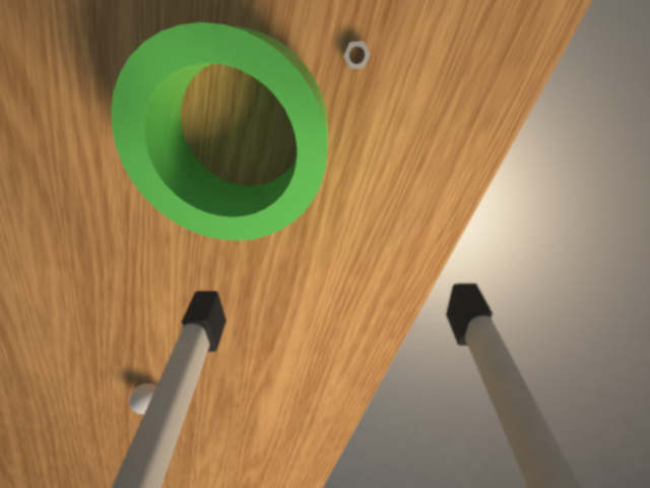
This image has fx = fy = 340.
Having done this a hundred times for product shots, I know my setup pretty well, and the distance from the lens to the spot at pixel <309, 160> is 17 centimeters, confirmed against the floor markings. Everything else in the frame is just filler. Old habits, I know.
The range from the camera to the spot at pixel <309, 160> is 17 centimeters.
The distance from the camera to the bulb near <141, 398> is 31.2 centimeters.
